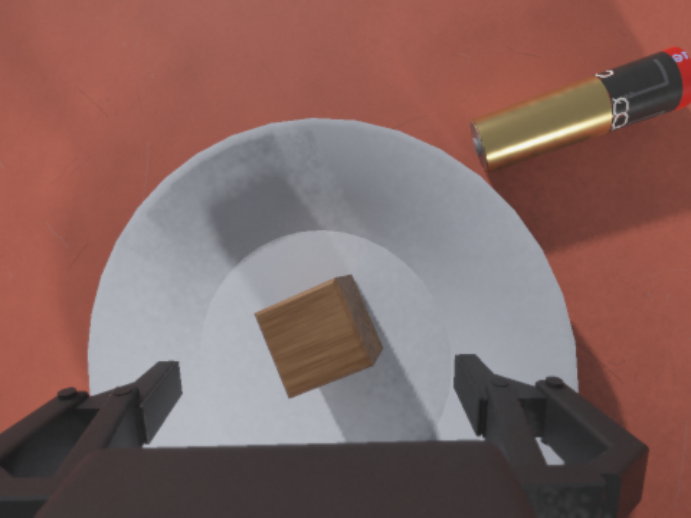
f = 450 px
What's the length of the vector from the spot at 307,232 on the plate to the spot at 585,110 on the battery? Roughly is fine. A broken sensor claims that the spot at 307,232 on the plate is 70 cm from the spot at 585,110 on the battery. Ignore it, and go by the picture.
about 11 cm

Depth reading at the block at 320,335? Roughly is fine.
about 15 cm

